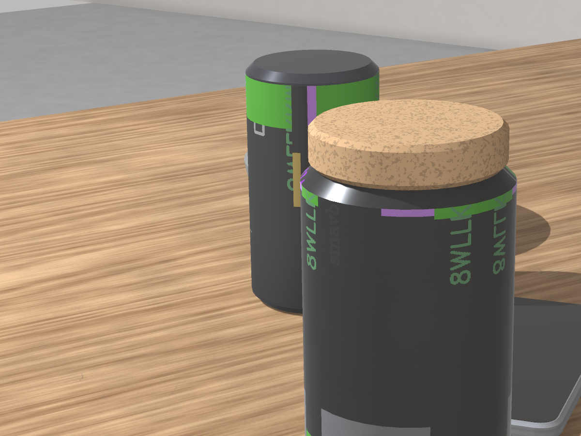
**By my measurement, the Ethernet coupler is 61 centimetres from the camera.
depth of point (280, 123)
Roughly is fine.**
74 centimetres

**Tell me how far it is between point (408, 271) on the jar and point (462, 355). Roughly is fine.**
4 centimetres

